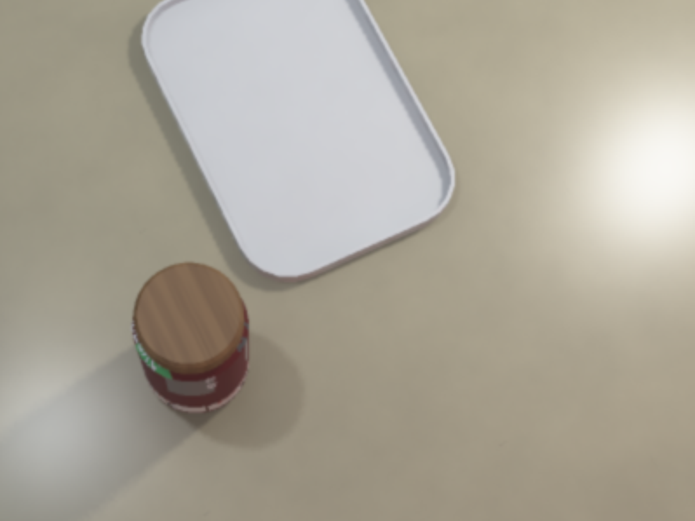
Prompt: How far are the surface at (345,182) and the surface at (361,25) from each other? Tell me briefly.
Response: I get 104 millimeters.

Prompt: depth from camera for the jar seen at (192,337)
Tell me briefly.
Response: Roughly 616 millimeters from the viewpoint.

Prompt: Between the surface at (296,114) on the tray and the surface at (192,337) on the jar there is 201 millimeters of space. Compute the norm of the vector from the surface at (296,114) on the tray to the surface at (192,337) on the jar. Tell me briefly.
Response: Straight line: 201 millimeters.

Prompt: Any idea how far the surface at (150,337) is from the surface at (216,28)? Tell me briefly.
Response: 246 millimeters

